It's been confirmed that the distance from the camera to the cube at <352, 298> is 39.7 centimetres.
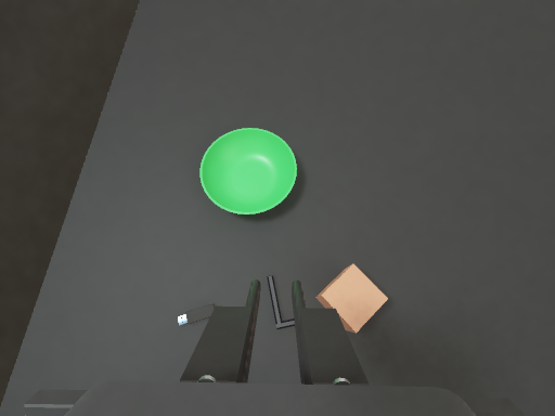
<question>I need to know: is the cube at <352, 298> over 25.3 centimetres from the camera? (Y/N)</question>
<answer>Y.</answer>
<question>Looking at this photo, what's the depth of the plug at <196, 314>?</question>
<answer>44.5 centimetres.</answer>
